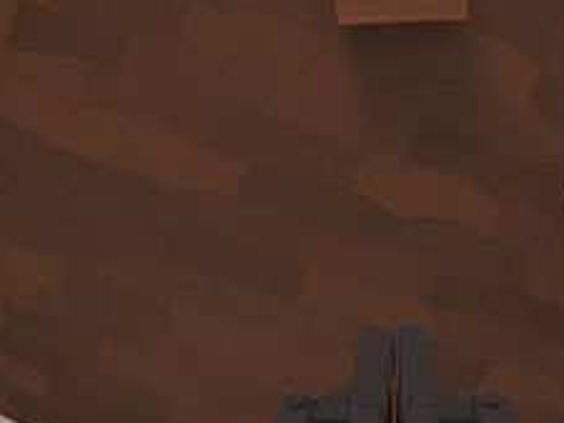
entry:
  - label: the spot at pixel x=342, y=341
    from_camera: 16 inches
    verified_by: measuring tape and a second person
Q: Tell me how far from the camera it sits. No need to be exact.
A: 16 inches
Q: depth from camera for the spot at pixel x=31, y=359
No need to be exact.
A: around 19 inches
